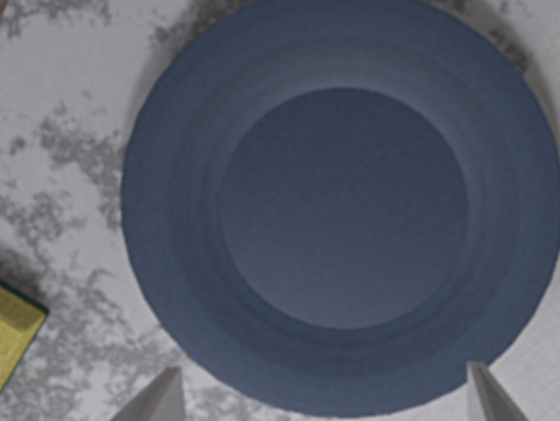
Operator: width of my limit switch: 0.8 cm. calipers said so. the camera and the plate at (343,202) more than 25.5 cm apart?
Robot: Yes
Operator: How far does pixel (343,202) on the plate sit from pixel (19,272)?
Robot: 20.4 cm
